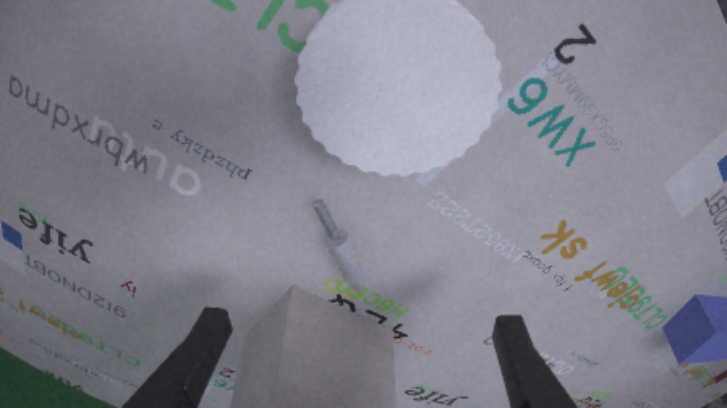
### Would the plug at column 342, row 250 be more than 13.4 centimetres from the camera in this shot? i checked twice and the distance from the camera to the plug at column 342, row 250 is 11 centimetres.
no

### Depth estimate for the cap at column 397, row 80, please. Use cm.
7.2 centimetres

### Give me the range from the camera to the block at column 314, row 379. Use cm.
11 centimetres

